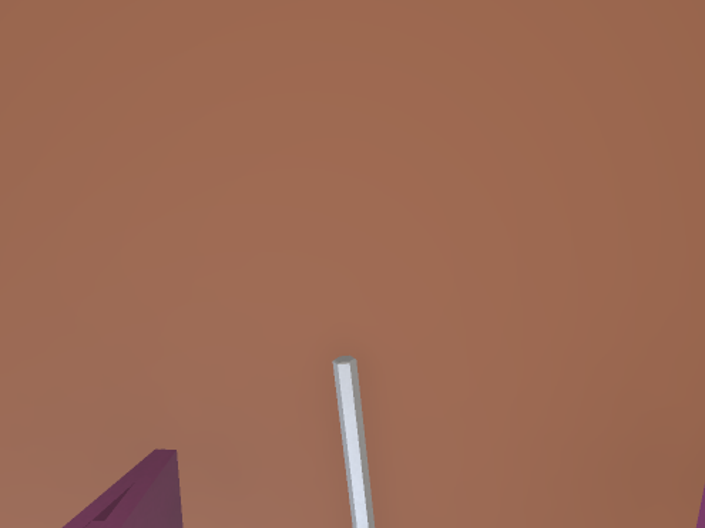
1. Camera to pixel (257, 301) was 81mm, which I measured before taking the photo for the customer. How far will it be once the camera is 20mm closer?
61mm.
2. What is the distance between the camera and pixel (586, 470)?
Roughly 83mm.
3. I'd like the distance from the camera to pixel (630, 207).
Roughly 75mm.
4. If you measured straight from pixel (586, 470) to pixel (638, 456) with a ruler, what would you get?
Roughly 8mm.
